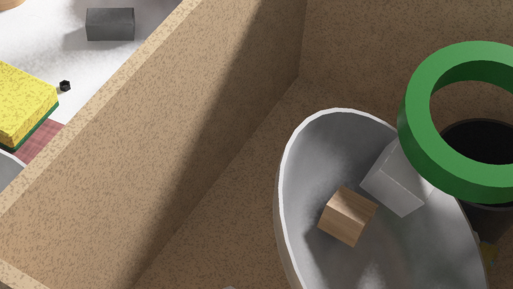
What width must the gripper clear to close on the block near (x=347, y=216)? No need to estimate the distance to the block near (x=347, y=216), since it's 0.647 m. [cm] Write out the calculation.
Depth = 64.7 cm (given)
Endpoints: (327, 204), (367, 227)
Size in the image = sqrt((367 - 327)^2 + (227 - 204)^2) = 46 px
Focal length: about 860 px
Physical size = depth * size in the image / focal length = 64.7 * 46 / 860 = 3.5 cm
